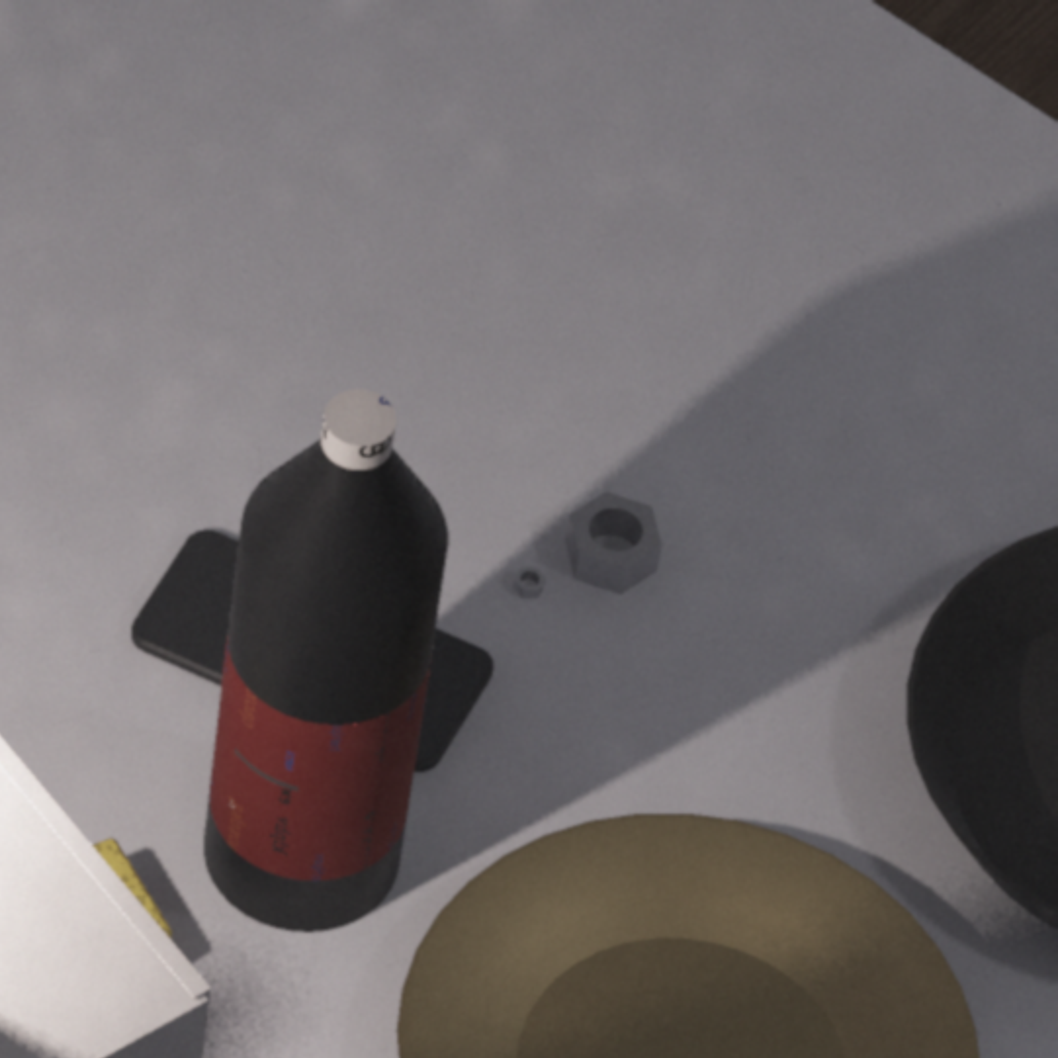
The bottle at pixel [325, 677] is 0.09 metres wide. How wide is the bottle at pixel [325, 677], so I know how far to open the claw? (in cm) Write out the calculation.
True size = 9.0 cm, as given
There's nothing to calculate: the width is 9.0 cm.
